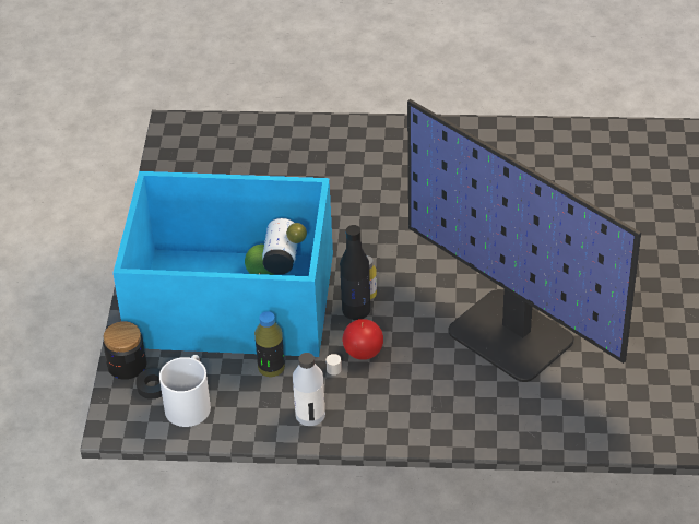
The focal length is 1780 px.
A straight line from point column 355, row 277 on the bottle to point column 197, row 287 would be 33 centimetres long.
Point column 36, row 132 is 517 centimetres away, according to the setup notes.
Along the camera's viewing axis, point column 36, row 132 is 517 centimetres out.
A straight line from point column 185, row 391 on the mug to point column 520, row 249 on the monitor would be 71 centimetres long.
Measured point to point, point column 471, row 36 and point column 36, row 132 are 134 centimetres apart.
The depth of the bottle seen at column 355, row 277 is 363 centimetres.
